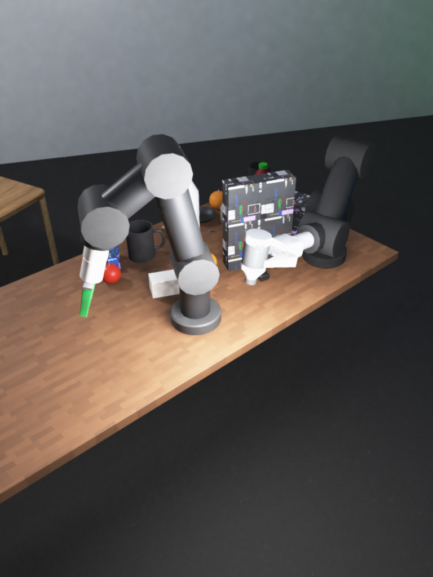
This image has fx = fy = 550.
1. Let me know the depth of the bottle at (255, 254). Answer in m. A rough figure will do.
1.3 m
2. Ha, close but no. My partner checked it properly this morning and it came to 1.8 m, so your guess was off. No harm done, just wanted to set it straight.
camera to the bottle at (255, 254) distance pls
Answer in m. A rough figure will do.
1.8 m
